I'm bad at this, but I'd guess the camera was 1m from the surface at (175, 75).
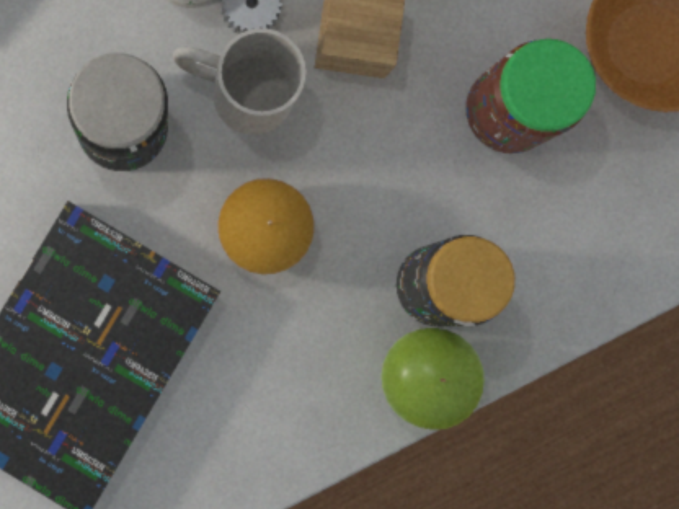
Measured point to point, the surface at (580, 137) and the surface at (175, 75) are 0.333m apart.
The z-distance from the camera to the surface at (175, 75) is 1.121m.
